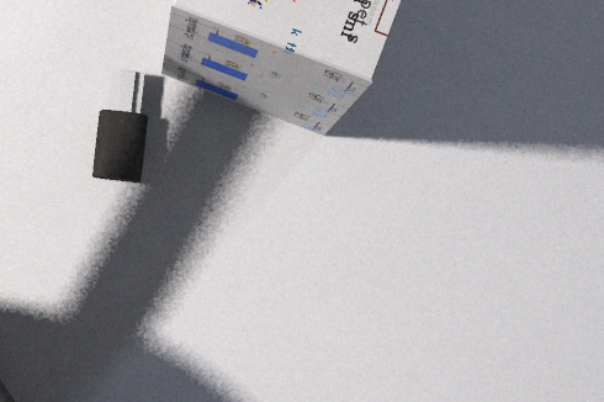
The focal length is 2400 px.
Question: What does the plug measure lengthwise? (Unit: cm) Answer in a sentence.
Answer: The overall length of the plug works out to 3.9cm.

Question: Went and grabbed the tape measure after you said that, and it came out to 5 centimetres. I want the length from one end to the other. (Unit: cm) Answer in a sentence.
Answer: The span of the plug along its longest direction is 5cm.

